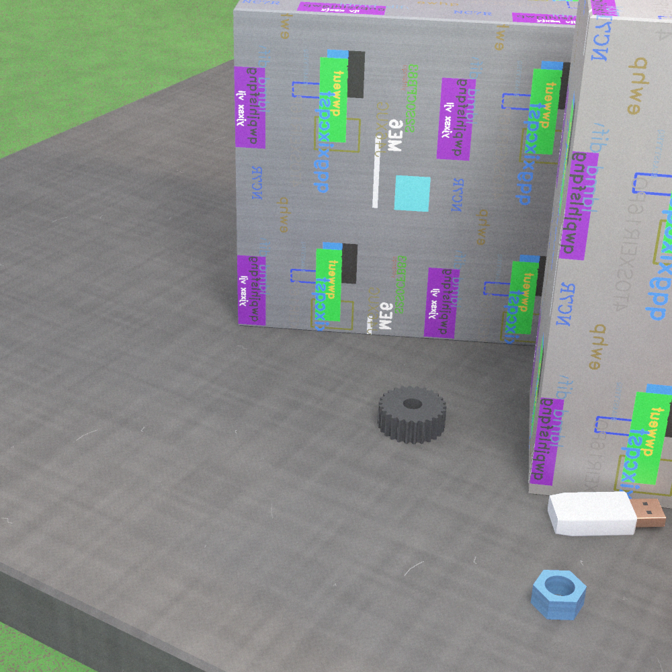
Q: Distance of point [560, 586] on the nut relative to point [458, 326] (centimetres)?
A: 17.7 cm
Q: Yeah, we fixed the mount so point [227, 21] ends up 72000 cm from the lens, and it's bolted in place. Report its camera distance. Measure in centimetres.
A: 72000 cm can't be right. It looks like about 324.1 cm.
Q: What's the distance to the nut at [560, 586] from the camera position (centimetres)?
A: 43.2 cm
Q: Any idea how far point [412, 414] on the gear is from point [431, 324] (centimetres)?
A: 8.3 cm
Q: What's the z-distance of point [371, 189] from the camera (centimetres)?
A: 55.2 cm
